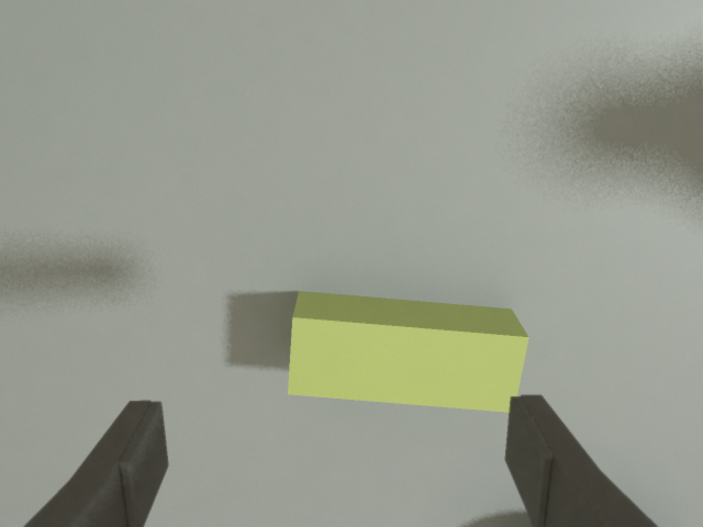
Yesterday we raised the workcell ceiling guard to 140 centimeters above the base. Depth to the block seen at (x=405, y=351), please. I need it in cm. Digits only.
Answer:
20.1
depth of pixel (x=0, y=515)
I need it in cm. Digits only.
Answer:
25.2
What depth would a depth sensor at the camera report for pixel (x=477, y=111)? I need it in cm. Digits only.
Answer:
19.9
